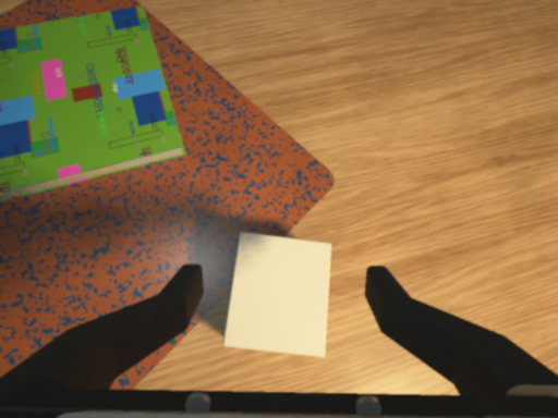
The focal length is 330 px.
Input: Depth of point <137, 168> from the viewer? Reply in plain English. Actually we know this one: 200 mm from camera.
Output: Measured from the camera, point <137, 168> is 200 mm away.
